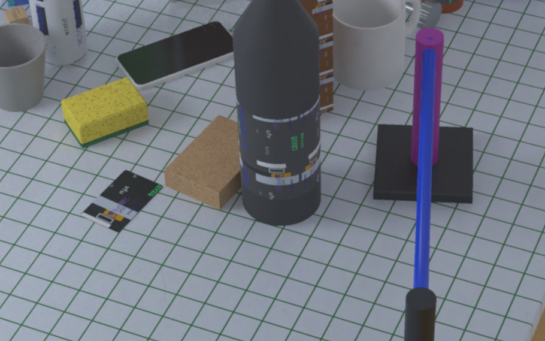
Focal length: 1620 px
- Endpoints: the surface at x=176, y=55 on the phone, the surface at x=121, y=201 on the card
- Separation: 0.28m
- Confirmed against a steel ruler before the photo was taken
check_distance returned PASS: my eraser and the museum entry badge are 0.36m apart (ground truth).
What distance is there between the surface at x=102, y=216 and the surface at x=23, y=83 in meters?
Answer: 0.23
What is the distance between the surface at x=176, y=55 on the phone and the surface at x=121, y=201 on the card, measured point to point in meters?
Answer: 0.28
